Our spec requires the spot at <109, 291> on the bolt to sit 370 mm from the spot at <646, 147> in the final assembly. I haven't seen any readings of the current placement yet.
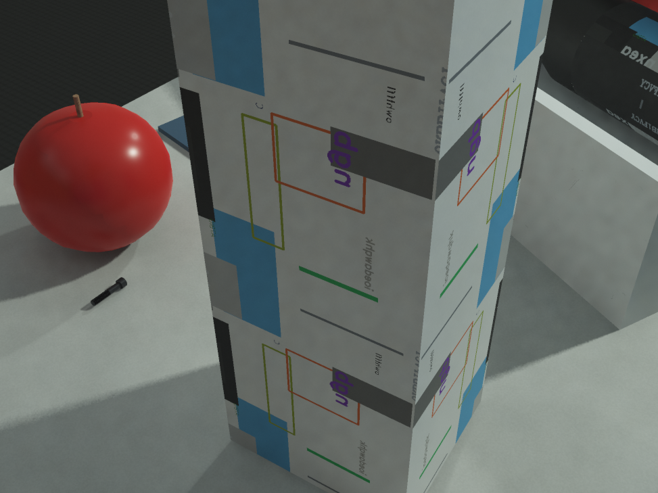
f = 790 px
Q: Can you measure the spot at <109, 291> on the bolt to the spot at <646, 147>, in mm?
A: My estimate is 298 mm.
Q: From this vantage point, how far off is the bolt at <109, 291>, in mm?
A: The depth is 355 mm.
